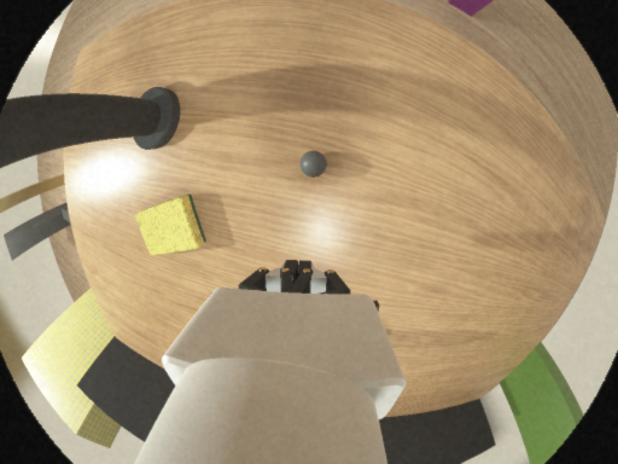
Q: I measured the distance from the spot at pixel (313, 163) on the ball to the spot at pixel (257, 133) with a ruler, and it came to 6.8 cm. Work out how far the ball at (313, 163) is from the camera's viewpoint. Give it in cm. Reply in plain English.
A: The depth of the ball at (313, 163) is 16.6 cm.
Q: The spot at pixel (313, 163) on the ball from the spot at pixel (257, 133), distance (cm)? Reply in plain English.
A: Straight-line distance, the spot at pixel (313, 163) on the ball to the spot at pixel (257, 133): 6.8 cm.
